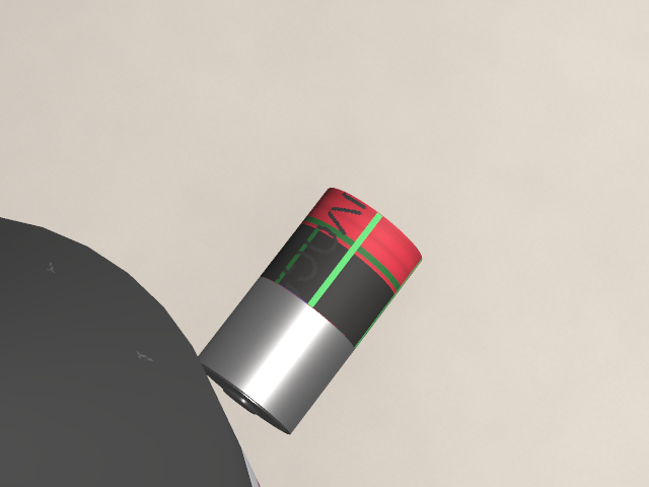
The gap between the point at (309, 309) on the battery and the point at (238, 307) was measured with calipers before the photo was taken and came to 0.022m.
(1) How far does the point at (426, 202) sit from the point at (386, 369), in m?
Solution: Straight line: 0.051 metres.
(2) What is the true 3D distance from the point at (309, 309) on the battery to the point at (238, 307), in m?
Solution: 0.022 metres
